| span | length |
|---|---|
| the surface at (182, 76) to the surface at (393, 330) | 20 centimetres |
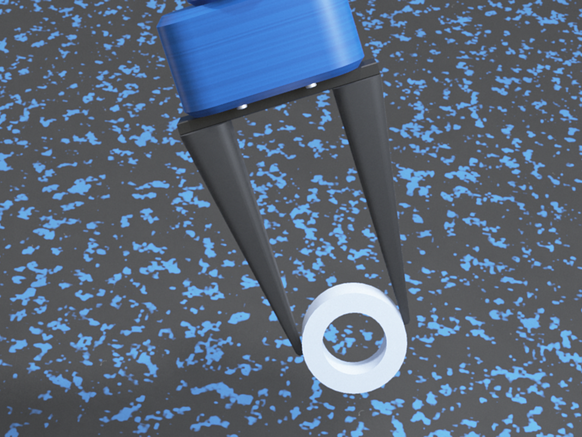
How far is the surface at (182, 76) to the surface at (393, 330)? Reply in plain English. 20 centimetres
